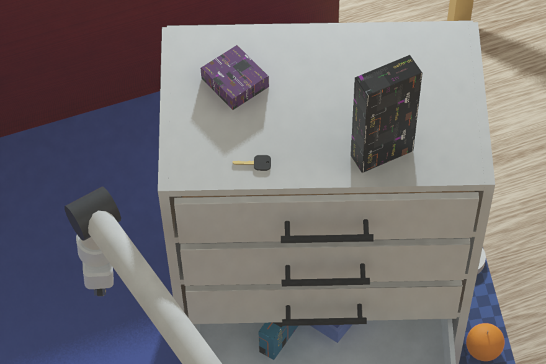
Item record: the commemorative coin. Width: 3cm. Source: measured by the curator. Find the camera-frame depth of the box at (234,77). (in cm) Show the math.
Physical span ≈ 8.2 cm
Edges: (216, 57), (253, 96)
Span in pixels = √((253 - 216)² + (96 - 57)²) = 54 px
Focal length ≈ 1500 px
Distance from the camera = focal length × physical span / span in pixels = 1500 × 8.2 / 54 = 227.8 cm
